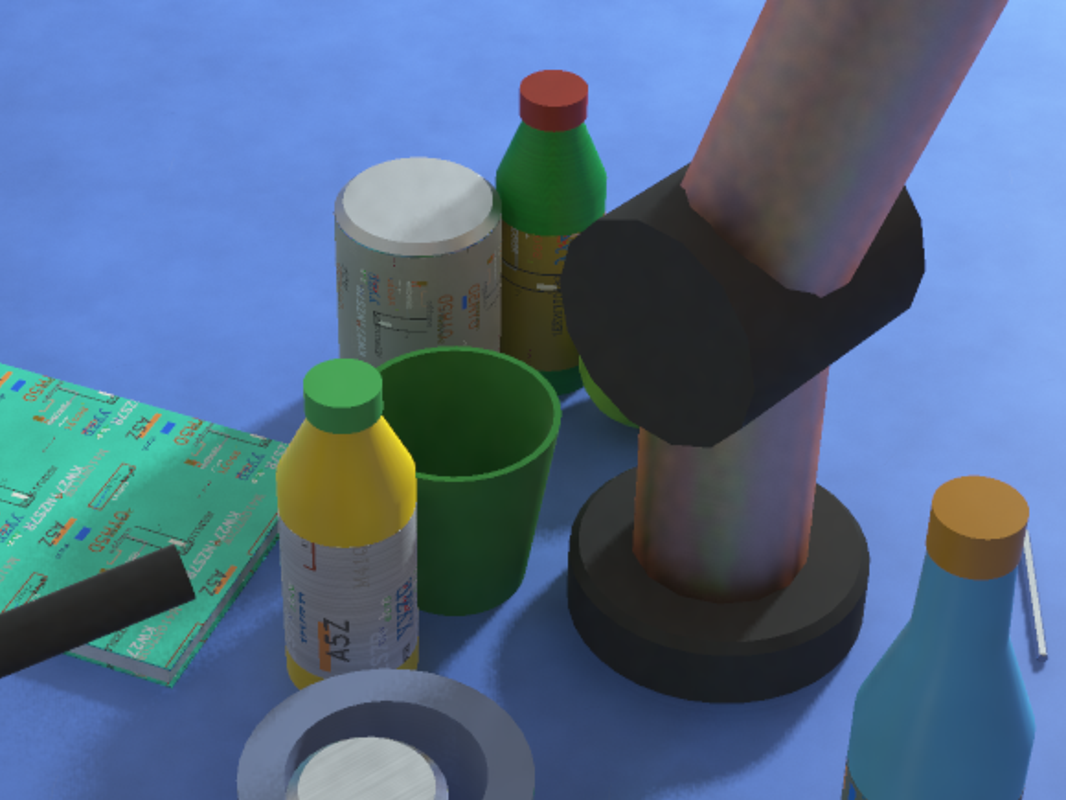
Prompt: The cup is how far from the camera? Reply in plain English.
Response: The camera depth at the cup is 112.8 centimetres.

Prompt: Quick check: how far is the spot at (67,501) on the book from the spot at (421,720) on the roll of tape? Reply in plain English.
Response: The distance from the spot at (67,501) on the book to the spot at (421,720) on the roll of tape is 22.6 centimetres.

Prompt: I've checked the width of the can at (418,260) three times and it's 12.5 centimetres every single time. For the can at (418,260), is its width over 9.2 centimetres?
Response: yes

